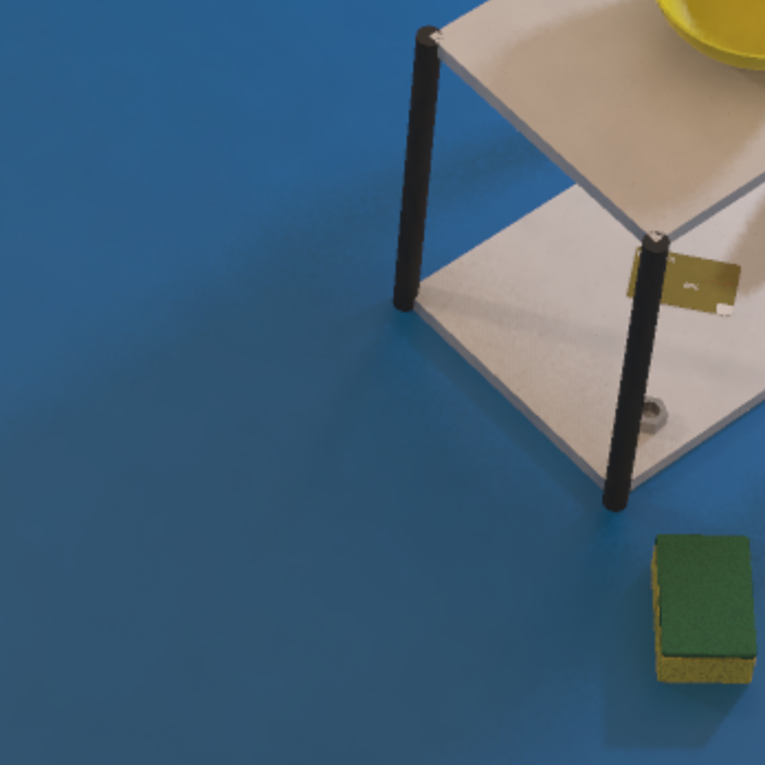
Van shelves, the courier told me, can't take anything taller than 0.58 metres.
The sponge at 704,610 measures 0.07 metres across.
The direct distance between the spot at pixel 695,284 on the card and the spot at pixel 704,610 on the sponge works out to 0.33 metres.
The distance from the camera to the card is 3.52 metres.
